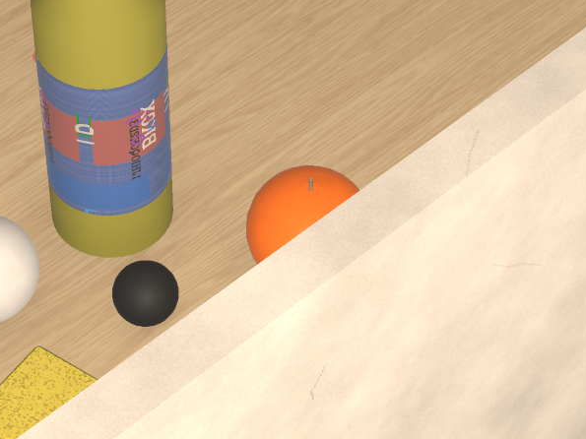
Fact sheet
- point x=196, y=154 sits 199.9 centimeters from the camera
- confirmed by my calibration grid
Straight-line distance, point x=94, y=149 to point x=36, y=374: 18.8 centimeters.
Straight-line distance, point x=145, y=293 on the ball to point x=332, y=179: 18.2 centimeters.
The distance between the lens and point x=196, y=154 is 199.9 centimeters.
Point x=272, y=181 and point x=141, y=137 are 12.1 centimeters apart.
